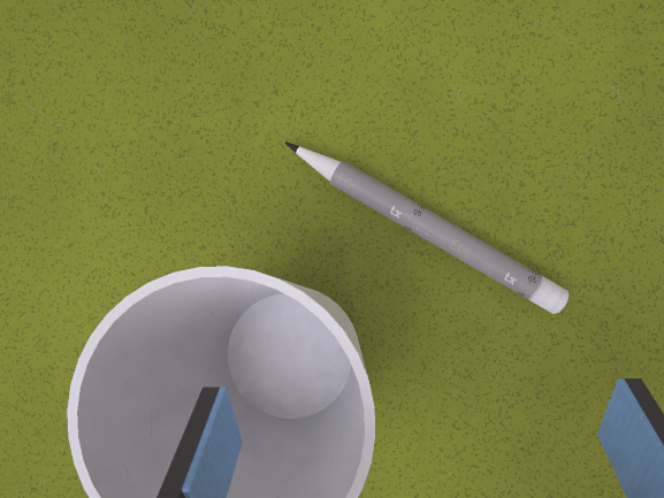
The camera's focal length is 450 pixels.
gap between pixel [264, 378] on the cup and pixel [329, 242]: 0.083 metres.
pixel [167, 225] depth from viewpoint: 0.268 metres
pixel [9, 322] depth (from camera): 0.286 metres
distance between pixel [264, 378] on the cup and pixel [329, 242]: 0.083 metres
